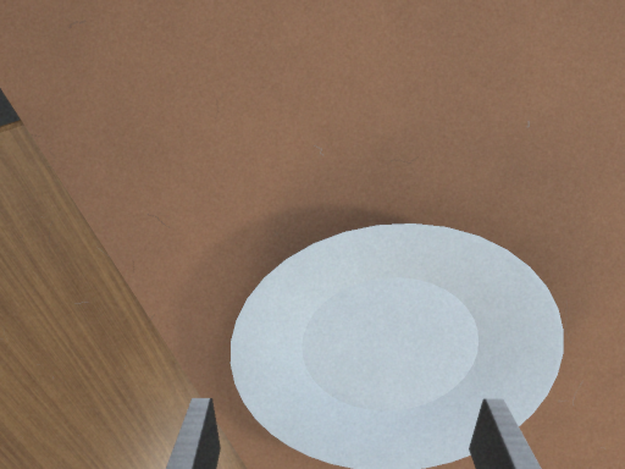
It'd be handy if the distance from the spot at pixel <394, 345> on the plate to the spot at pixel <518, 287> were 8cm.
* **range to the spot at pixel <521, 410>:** 24cm
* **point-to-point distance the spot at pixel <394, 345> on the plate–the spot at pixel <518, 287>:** 7cm
